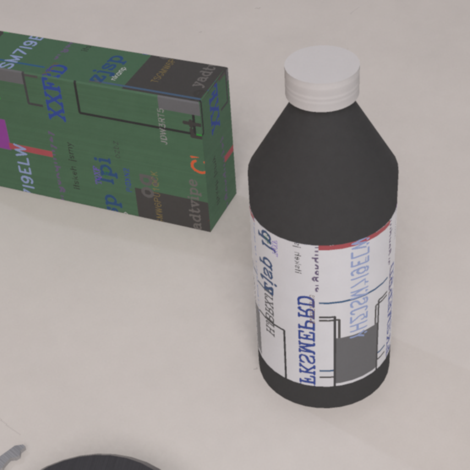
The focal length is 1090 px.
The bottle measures 6 cm across.
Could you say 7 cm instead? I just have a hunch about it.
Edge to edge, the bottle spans 6 cm.
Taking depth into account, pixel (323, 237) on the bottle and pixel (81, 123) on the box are 21 cm apart.
